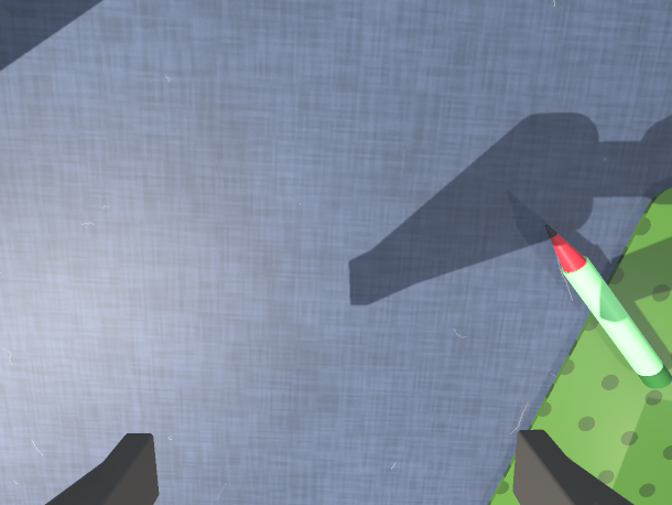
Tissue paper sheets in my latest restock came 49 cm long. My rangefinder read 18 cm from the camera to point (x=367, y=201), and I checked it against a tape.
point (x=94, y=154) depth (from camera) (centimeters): 17
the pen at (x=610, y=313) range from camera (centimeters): 18
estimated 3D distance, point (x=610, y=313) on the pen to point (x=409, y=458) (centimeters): 12
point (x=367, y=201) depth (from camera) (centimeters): 18
